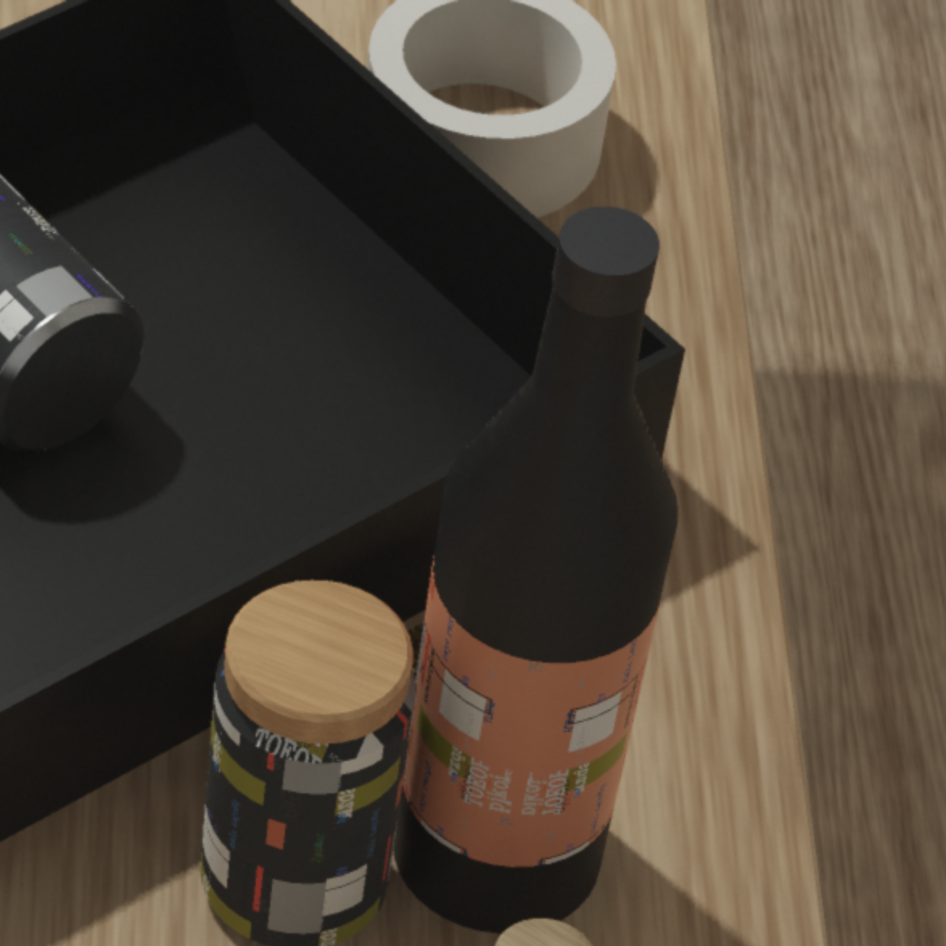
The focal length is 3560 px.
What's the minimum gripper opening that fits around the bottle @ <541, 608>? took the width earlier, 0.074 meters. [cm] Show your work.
Real span ≈ 7.4 cm (given)
There's nothing to calculate: the width is 7.4 cm.
